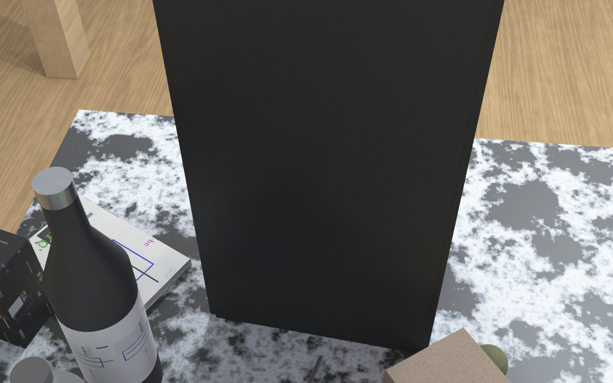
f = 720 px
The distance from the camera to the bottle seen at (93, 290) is 60.2 cm.
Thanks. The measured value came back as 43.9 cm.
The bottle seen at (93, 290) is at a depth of 43.9 cm.
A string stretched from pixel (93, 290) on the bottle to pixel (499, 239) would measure 37.1 cm.
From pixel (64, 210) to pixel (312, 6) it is 17.7 cm.
